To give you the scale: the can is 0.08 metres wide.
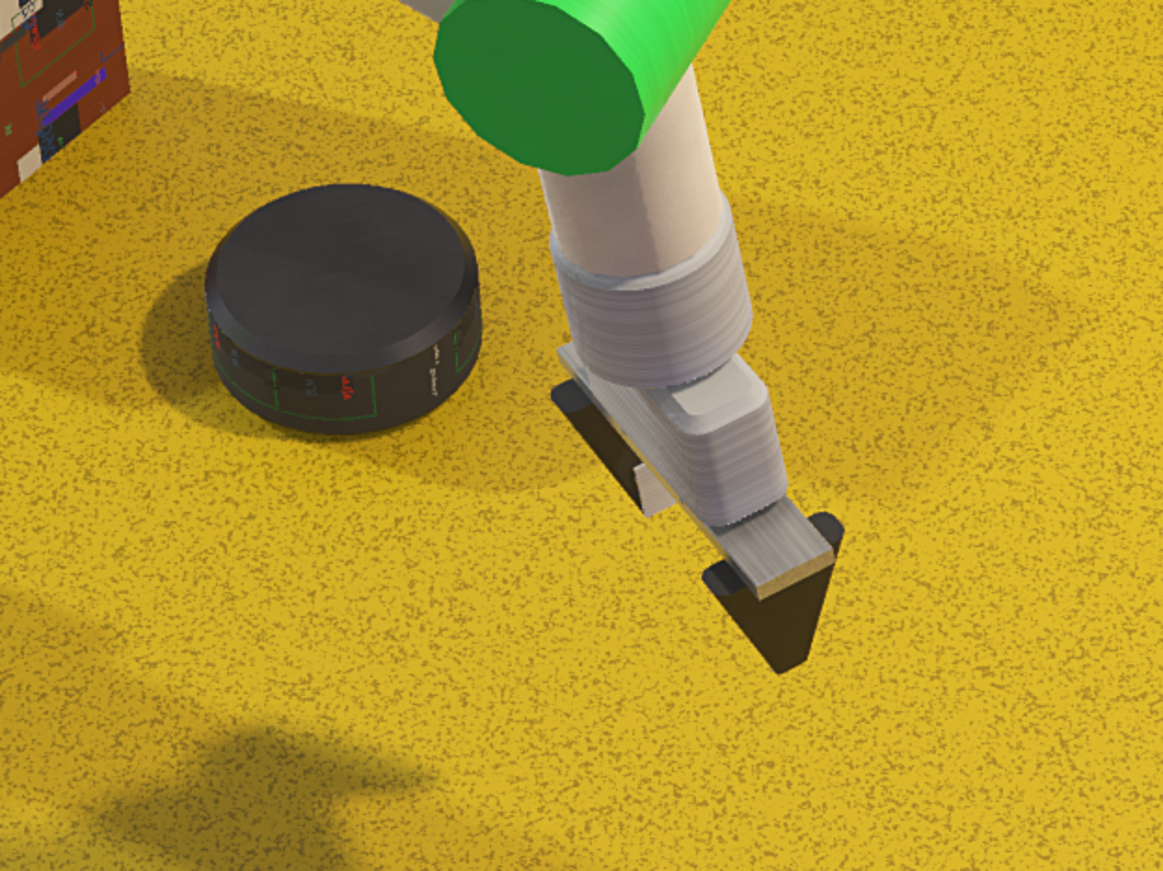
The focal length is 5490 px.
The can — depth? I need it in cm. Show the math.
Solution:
True size ≈ 8.0 cm, as given
Opposite edges: (208, 319), (479, 299)
Size in pixels = √((479 − 208)² + (319 − 299)²) = 272 px
Depth = focal length × true size ÷ size in pixels = 5490 × 8.0 ÷ 272 = 161.5 cm
